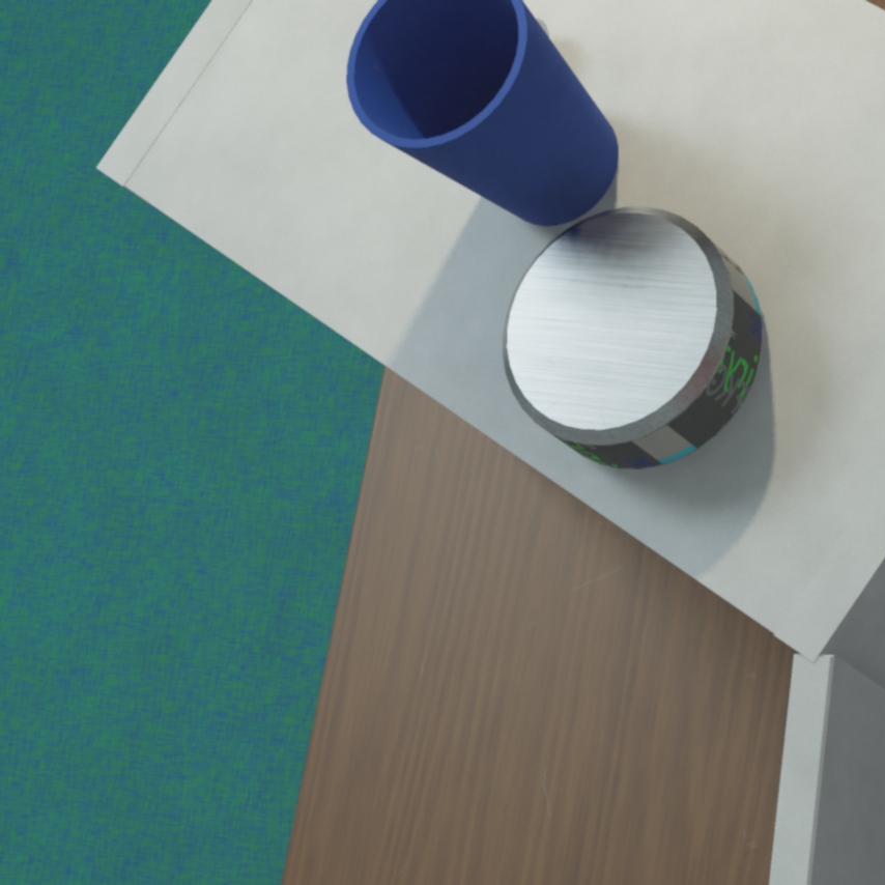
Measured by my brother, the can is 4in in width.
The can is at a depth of 40in.
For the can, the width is 4in.
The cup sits 42in from the camera.
